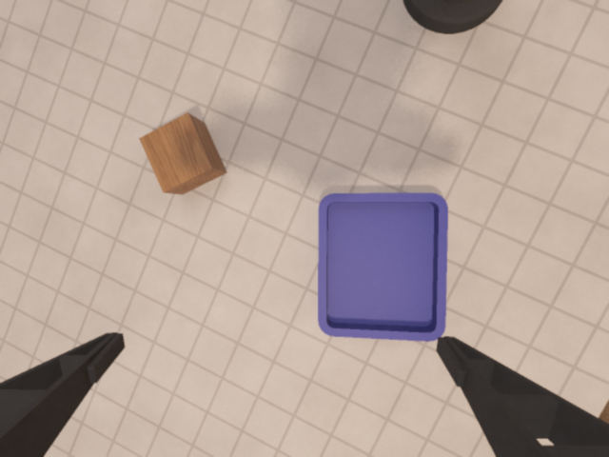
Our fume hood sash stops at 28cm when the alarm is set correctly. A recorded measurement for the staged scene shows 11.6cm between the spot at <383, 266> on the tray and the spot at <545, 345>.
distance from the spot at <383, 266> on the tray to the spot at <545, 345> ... 11.6cm.
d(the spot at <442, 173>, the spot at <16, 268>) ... 33.4cm.
